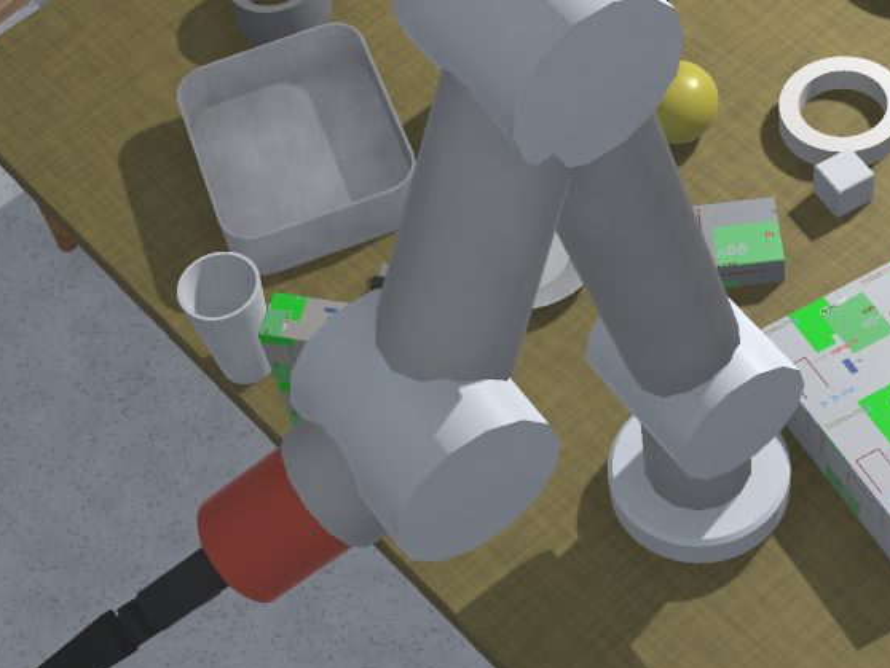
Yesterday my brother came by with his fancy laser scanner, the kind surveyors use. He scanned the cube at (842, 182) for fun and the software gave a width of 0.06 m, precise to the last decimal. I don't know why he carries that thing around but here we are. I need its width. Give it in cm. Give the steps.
Actual span ≈ 6.0 cm, as given
No estimate is needed, so the answer is 6.0 cm.
